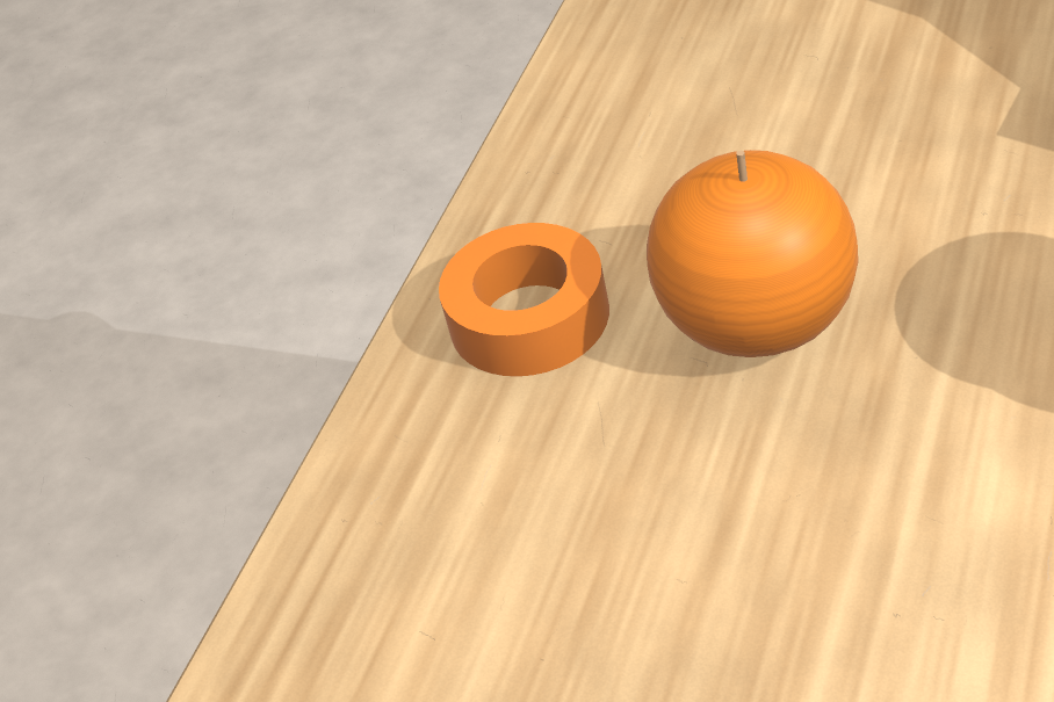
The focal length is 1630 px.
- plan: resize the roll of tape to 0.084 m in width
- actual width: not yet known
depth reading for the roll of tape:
0.525 m
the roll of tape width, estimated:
0.053 m
